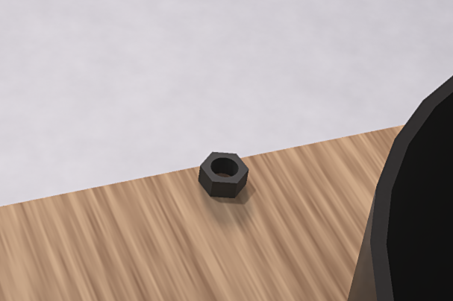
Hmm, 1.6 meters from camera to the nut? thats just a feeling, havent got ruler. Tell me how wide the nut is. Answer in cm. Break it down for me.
Depth ~ 34.1 cm
Edge pixels: (199, 172), (246, 178)
Apparent size = sqrt((246 - 199)**2 + (178 - 172)**2) = 47 px
Focal length ~ 1140 px
True size = depth * apparent size / focal length = 34.1 * 47 / 1140 = 1.4 cm
